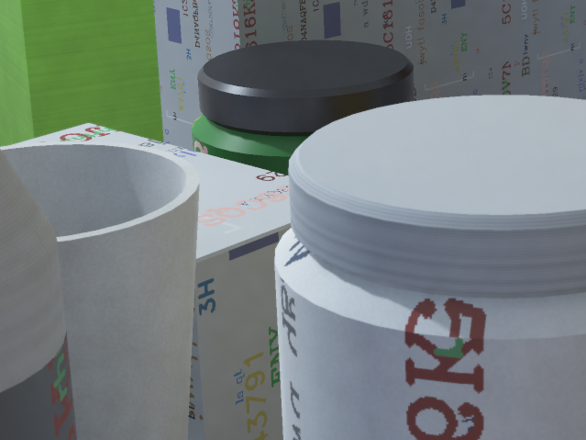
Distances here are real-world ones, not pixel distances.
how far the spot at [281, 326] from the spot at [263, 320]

13.5cm

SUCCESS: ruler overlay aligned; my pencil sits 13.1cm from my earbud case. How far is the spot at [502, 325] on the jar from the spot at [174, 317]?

12.4cm

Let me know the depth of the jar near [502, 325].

26.4cm

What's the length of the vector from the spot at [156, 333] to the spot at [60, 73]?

164.1cm

